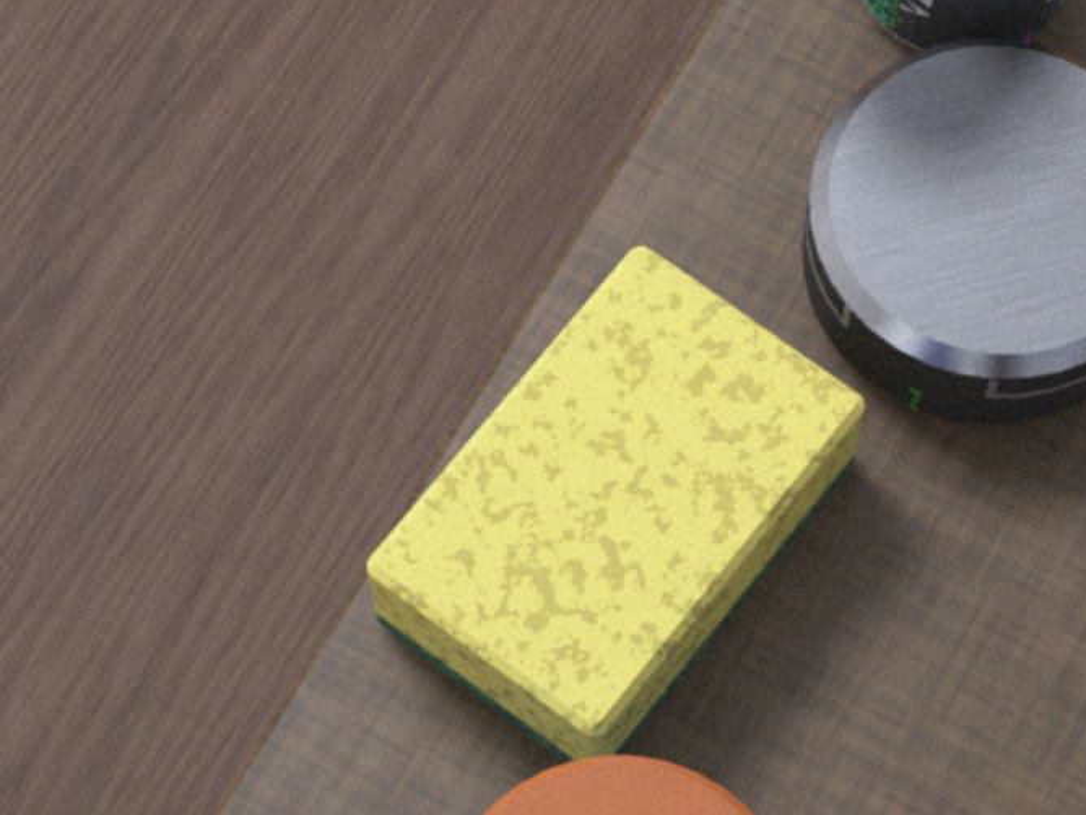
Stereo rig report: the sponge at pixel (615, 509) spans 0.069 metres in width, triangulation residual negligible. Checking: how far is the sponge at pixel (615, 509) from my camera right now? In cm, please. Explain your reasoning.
Physical size = 6.9 cm (as stated)
Endpoints: (496, 410), (738, 605)
Size in the image = √((738 − 496)² + (605 − 410)²) = 311 px
Focal length ≈ 3330 px
Distance = focal length × physical size ÷ size in the image = 3330 × 6.9 ÷ 311 = 73.9 cm
